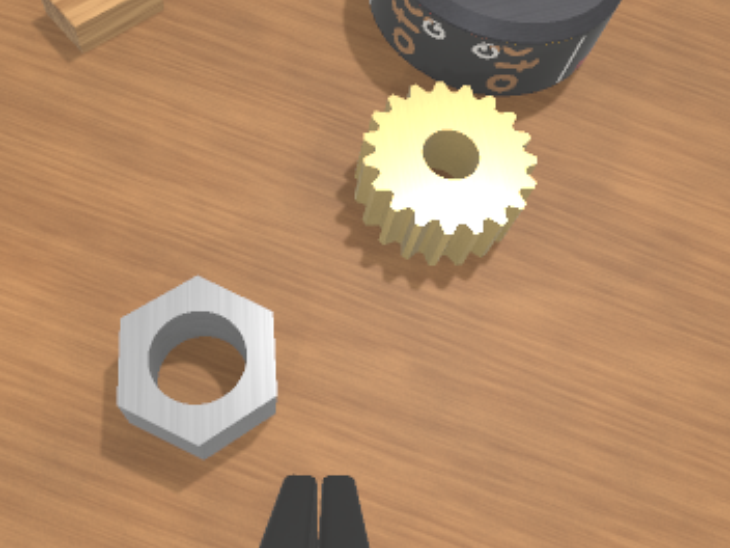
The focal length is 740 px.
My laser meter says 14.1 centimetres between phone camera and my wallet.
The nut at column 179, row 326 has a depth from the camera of 19.7 centimetres.
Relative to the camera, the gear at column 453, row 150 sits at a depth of 23.1 centimetres.
